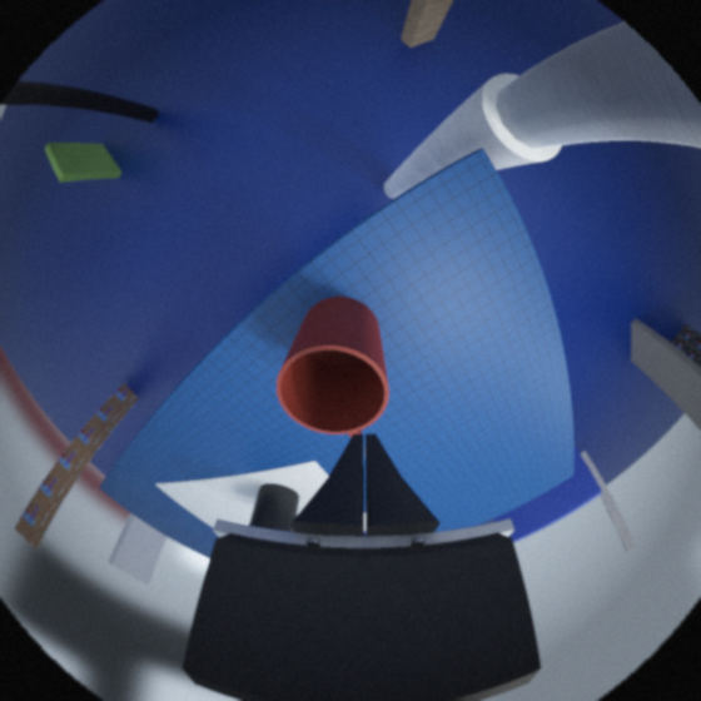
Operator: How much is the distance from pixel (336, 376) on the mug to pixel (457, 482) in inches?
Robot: 12.3 inches
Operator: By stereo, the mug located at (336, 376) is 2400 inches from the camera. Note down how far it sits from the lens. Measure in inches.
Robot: It looks closer to 10.3 inches, so I'd double-check that 2400 inches.
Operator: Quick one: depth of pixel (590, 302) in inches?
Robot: 43.7 inches
